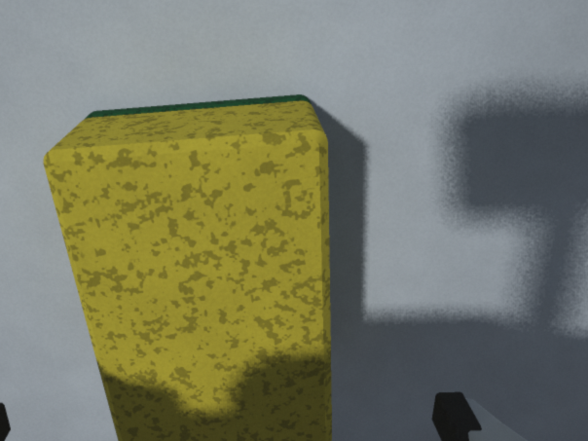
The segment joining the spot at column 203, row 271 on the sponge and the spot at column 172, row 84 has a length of 0.049 meters.
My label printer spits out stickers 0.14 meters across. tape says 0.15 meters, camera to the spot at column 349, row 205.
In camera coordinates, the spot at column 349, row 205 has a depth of 0.15 meters.
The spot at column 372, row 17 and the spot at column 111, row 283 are 0.089 meters apart.
